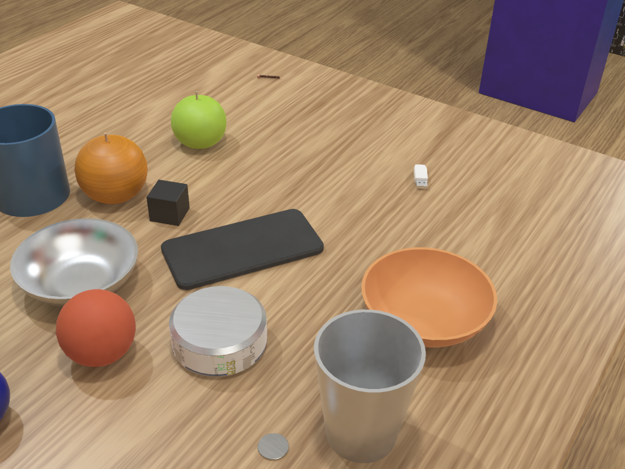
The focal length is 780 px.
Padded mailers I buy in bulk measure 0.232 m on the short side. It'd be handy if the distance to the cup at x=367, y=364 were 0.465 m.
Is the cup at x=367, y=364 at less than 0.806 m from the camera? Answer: yes
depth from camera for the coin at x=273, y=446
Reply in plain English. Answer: Maybe 0.616 m.
